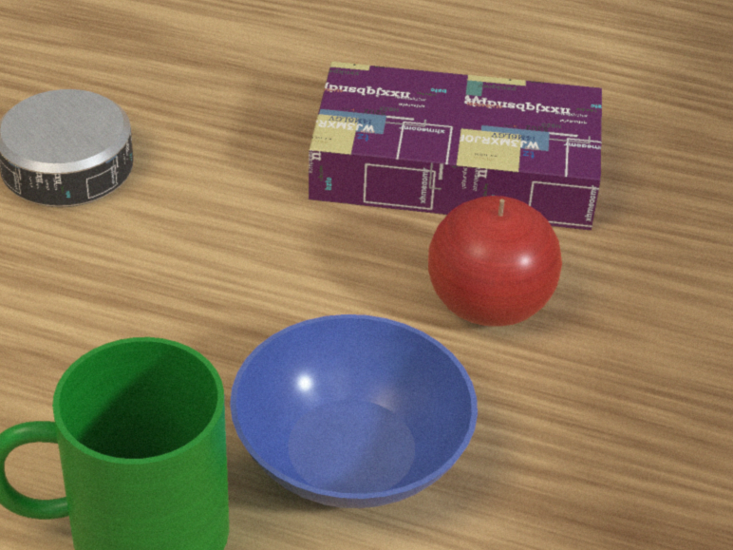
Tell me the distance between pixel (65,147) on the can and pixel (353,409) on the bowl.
My estimate is 25.7 centimeters.
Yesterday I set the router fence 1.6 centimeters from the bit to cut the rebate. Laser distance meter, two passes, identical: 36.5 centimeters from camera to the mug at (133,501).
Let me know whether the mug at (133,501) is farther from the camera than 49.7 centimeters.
no
